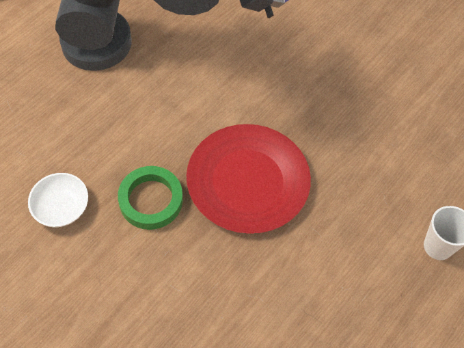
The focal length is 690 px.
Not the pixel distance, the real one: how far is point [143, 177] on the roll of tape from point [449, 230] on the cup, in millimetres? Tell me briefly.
Somewhere around 515 mm.
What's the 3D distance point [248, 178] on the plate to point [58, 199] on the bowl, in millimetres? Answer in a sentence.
That's roughly 331 mm.
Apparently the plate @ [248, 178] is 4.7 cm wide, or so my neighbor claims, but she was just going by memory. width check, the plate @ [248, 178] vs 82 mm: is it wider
yes
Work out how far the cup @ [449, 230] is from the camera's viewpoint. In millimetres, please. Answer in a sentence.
It's about 1118 mm away.
